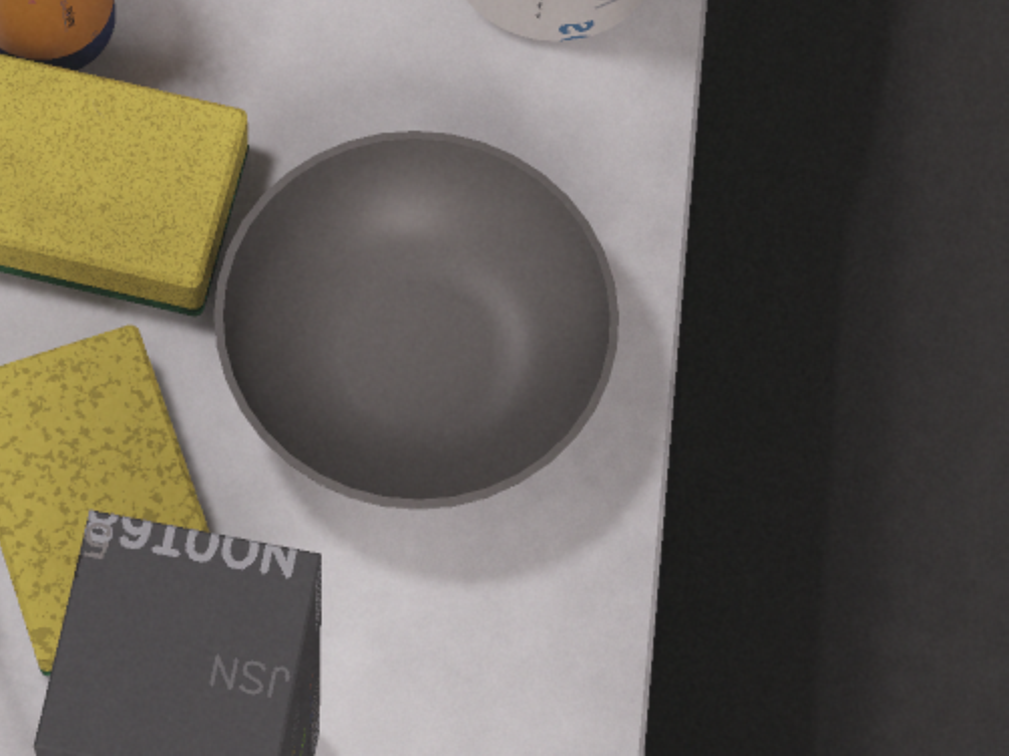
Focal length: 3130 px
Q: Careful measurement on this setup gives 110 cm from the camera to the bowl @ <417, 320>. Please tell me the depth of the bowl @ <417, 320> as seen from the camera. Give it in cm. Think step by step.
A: Depth = 110.0 cm (your figure)
So the depth is 110.0 cm.
